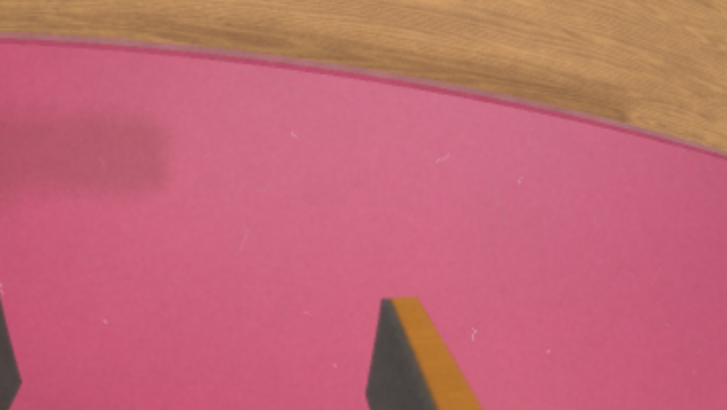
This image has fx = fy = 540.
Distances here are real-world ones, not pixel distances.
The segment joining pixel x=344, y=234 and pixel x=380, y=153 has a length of 0.04m.
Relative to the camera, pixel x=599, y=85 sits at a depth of 1m.
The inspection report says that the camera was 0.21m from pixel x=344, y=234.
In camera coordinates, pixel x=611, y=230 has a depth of 0.24m.
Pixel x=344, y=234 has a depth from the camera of 0.21m.
